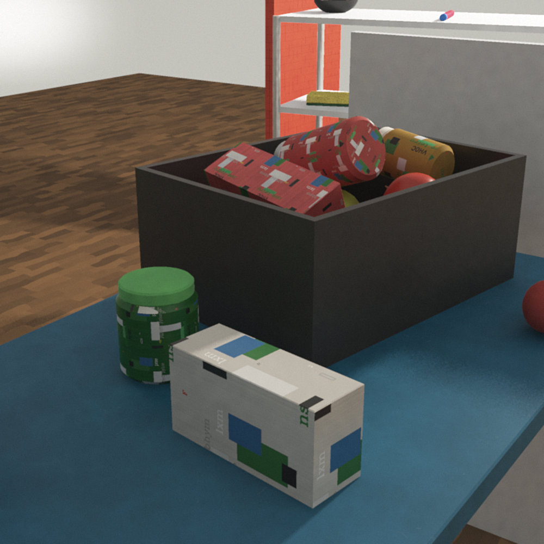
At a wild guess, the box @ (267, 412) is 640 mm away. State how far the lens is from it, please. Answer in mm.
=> approximately 705 mm
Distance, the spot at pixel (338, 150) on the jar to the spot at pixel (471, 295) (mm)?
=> approximately 254 mm
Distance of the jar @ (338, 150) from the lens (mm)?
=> approximately 1063 mm
